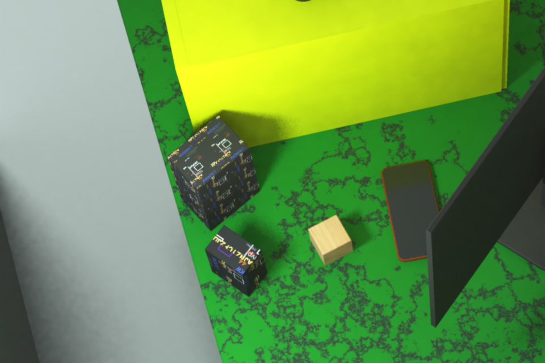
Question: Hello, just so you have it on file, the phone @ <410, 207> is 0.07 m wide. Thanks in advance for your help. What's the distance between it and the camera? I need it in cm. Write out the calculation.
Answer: Actual size = 7.0 cm (given)
Edges: (389, 216), (437, 206)
Size in pixels = √((437 - 389)² + (216 - 206)²) = 49 px
Focal length ≈ 2140 px
Depth = focal length · actual size / size in pixels = 2140 · 7.0 / 49 = 305.7 cm
